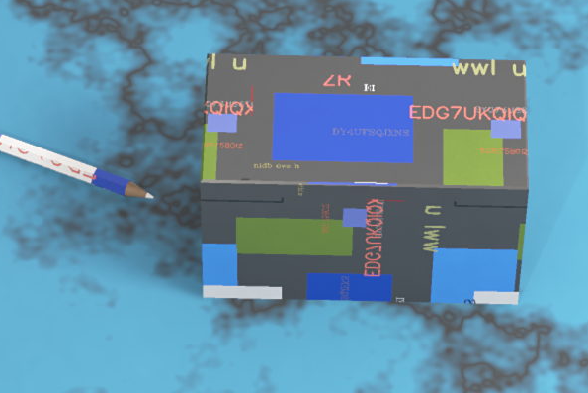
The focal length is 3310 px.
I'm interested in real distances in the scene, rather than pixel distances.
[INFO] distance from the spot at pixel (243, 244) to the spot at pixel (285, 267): 0.02 m
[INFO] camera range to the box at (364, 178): 1.2 m
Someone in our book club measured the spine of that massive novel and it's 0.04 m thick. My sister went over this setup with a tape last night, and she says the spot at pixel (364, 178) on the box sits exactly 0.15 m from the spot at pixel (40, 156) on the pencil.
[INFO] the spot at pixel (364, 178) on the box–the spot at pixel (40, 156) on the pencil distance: 0.15 m
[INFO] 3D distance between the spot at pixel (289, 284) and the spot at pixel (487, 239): 0.08 m
